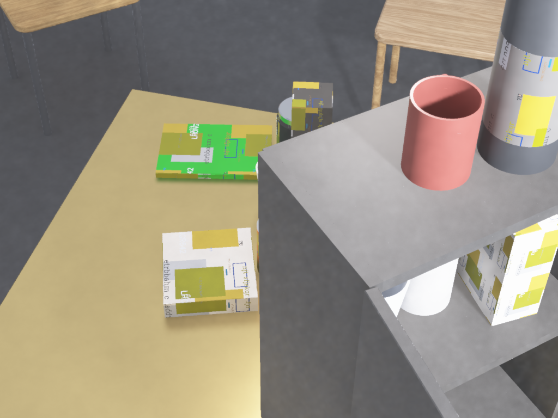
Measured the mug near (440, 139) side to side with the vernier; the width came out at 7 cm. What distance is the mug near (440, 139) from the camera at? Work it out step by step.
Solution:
Physical size = 7.0 cm (your figure)
Endpoints: (406, 125), (477, 139)
Size in pixels = √((477 − 406)² + (139 − 125)²) = 72 px
Focal length ≈ 940 px
Depth = focal length × physical size ÷ size in pixels = 940 × 7.0 ÷ 72 = 91.4 cm
